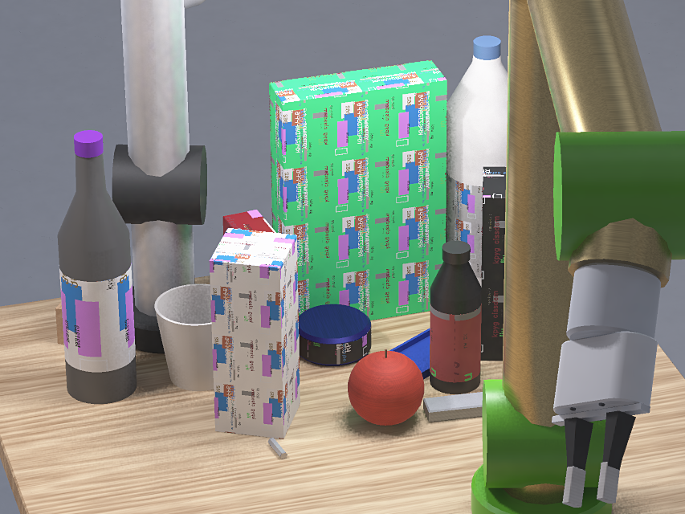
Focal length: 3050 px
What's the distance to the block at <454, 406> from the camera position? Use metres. Approximately 3.23 m.
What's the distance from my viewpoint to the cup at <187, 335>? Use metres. I'd say 3.24 m.
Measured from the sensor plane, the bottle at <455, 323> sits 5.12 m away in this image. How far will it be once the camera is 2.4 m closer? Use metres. That comes to 2.72 m.
